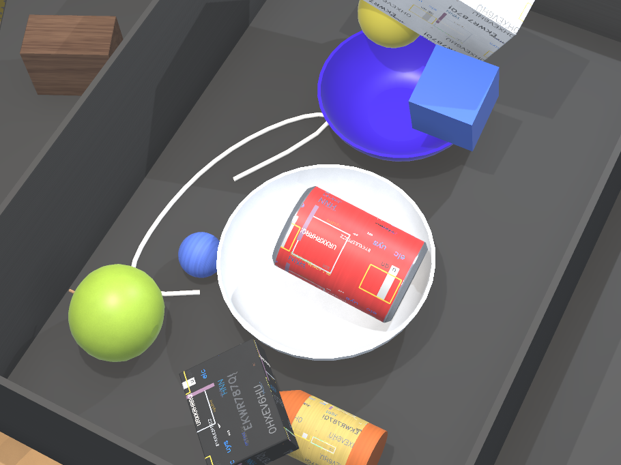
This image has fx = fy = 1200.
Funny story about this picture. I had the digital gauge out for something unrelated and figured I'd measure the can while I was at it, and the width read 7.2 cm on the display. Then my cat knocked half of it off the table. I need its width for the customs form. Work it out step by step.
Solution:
Physical size = 7.2 cm, as given
Answer: 7.2 cm
